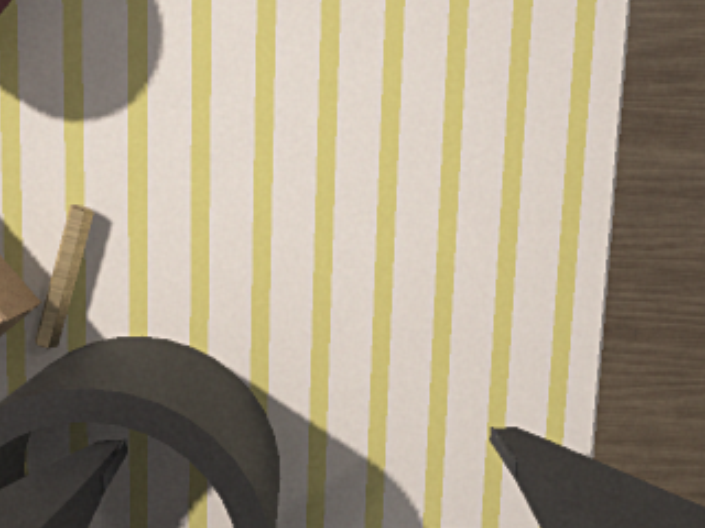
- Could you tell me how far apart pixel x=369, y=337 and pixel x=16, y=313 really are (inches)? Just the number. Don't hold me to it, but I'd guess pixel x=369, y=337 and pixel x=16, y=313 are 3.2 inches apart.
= 4.2
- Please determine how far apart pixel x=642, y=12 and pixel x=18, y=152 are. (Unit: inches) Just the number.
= 37.7
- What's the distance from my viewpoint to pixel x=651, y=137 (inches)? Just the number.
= 37.1
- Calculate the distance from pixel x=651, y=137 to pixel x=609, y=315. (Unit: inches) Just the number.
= 10.9
